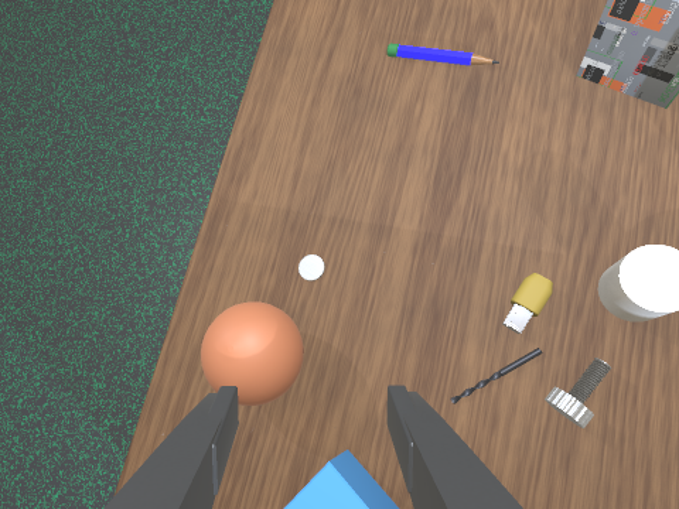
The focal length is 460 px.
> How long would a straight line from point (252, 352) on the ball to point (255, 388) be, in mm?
About 22mm.
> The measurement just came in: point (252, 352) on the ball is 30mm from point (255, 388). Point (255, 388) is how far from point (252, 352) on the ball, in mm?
It comes to 30mm.
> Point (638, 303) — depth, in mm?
That's 348mm.
